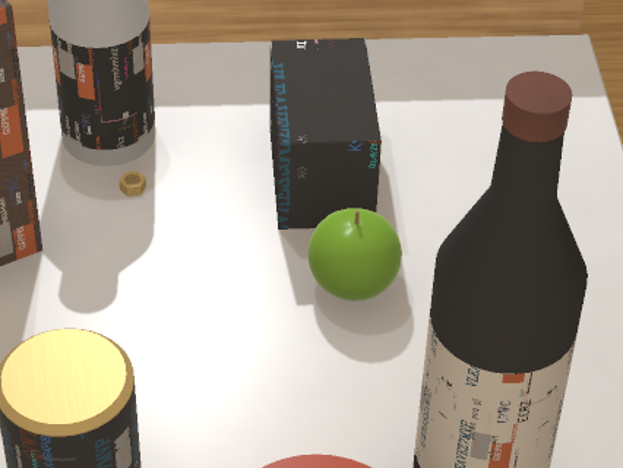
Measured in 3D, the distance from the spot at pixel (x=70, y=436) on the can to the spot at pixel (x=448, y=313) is 204 mm.
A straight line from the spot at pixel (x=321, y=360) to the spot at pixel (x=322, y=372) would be 10 mm long.
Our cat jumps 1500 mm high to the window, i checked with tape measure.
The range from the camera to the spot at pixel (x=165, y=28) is 1316 mm.
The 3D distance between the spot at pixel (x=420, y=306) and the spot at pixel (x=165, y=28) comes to 384 mm.
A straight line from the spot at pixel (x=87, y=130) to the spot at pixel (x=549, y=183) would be 449 mm long.
